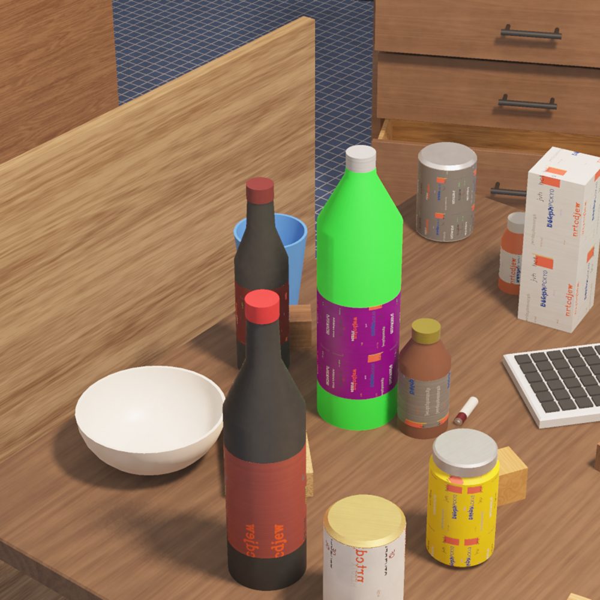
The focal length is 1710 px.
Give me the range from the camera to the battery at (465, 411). 184 cm
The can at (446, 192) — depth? 213 cm
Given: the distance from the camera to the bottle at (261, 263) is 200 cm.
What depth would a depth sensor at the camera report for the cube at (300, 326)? 212 cm
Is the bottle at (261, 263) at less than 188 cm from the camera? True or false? False
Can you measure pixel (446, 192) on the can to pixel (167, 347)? 50 cm
